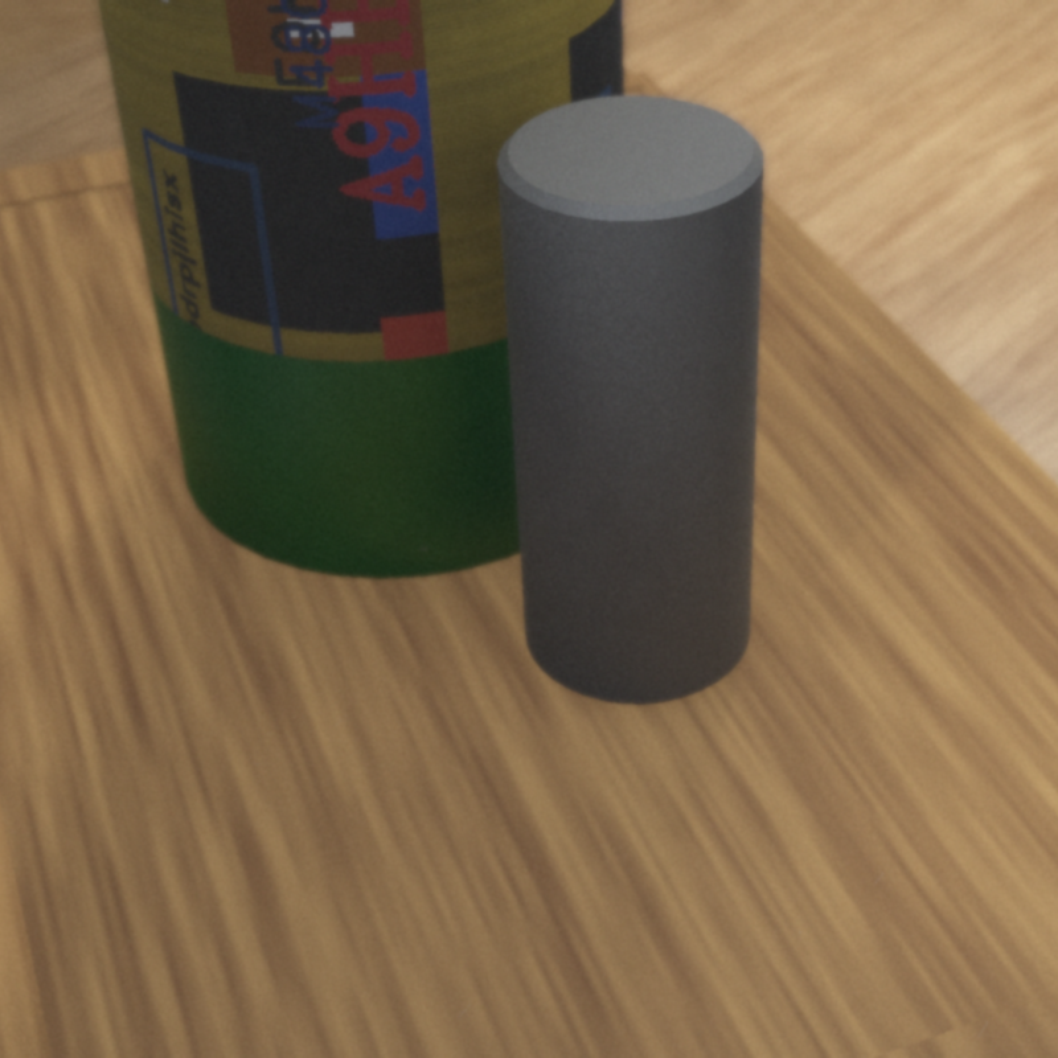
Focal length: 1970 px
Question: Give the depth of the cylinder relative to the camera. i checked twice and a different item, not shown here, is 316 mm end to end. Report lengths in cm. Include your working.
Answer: True size: about 8.4 cm
Opposite edges: (630, 95), (630, 704)
Apparent size = 704 - 95 = 609 px
Distance = focal length * true size / apparent size = 1970 * 8.4 / 609 = 27.2 cm
